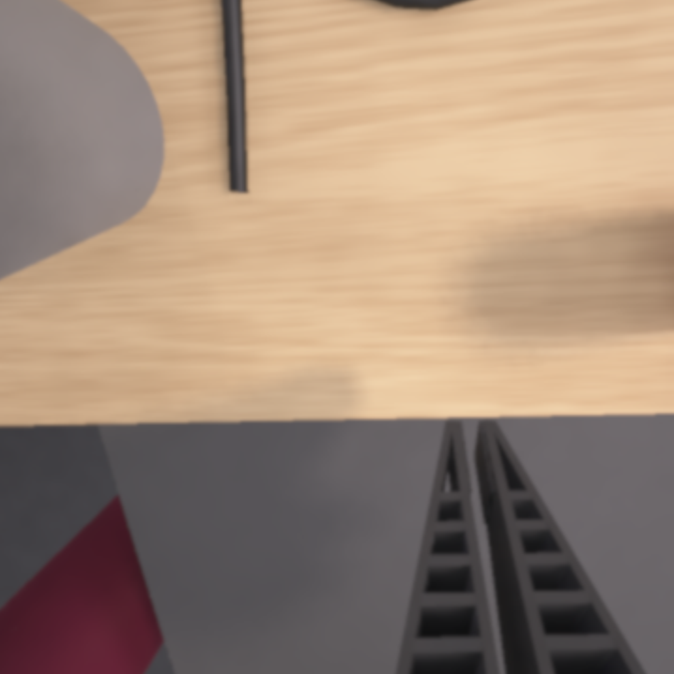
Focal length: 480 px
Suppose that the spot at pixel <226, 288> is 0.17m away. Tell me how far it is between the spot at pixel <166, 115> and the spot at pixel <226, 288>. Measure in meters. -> 0.053
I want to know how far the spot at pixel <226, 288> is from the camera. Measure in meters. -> 0.17
